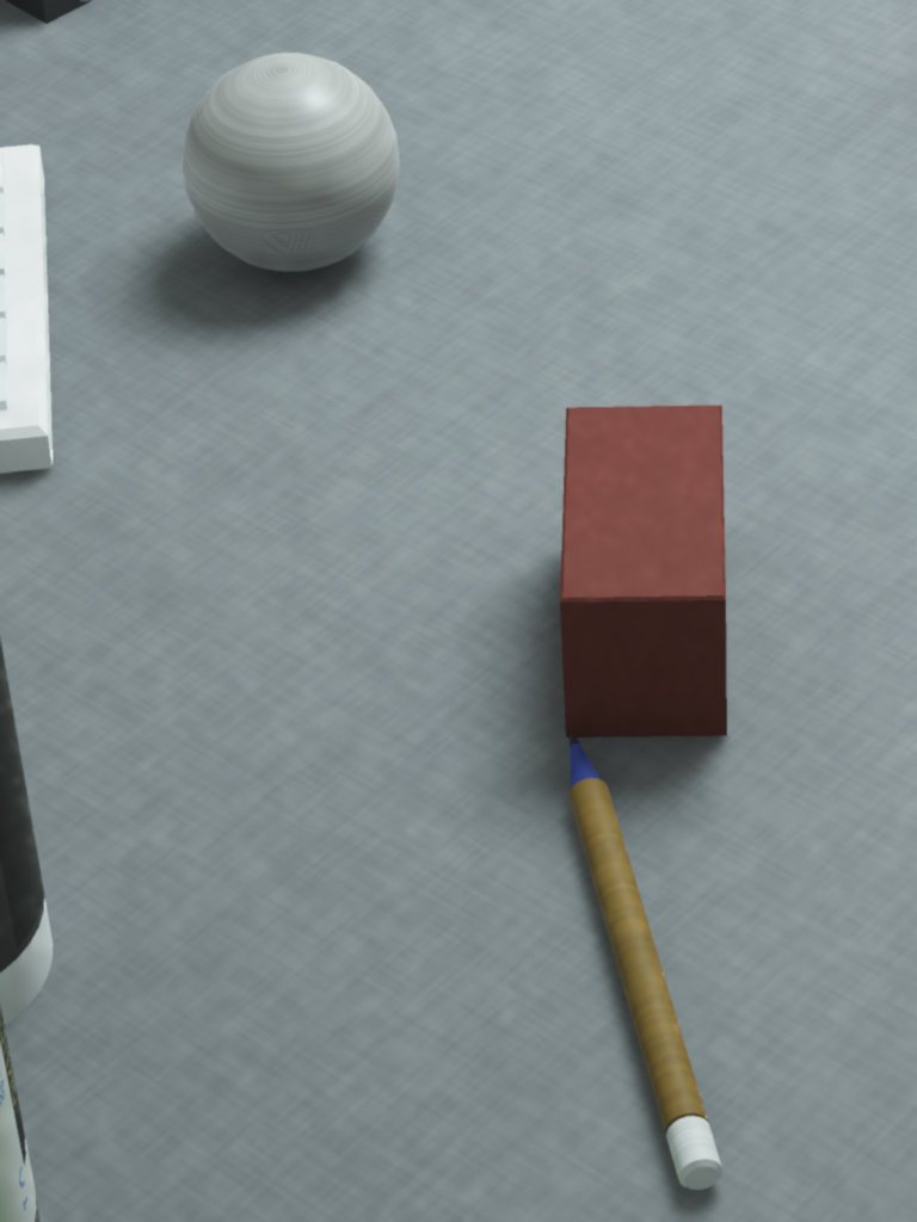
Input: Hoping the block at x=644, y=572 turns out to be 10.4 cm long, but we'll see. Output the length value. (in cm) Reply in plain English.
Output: Along its longest axis, the block at x=644, y=572 measures 8 cm.
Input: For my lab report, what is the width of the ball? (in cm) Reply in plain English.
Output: The true width of the ball is 5.6 cm.
